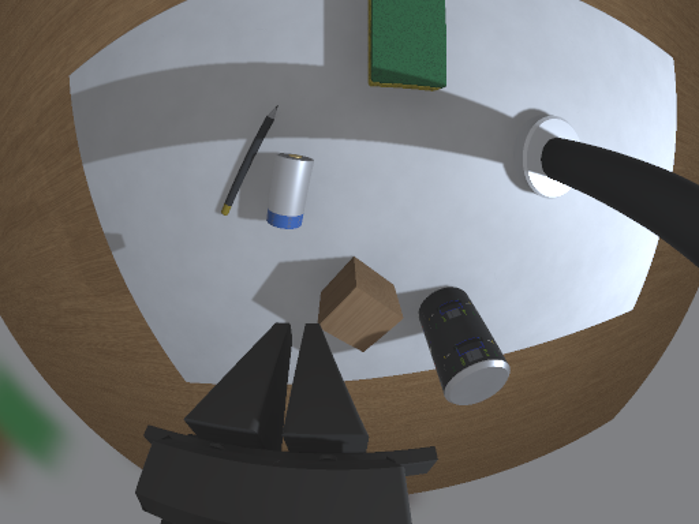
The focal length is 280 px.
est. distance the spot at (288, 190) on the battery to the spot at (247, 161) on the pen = 5.4 centimeters
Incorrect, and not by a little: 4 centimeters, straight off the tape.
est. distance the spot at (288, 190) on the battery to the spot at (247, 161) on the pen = 4 centimeters
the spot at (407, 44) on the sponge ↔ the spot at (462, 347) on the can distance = 19 centimeters
